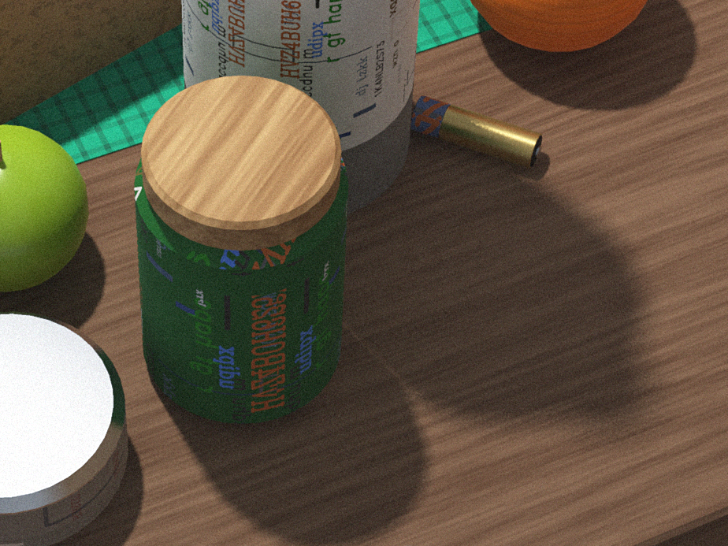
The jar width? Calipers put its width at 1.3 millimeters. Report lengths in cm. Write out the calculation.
1.3 millimeters can't be right, so I'll go by the picture.
Distance from the camera: about 92.5 cm
Edge pixels: (138, 249), (345, 249)
Size in pixels = 345 - 138 = 207 px
Focal length: about 2700 px
Real size = distance from the camera * size in pixels / focal length = 92.5 * 207 / 2700 = 7.1 cm
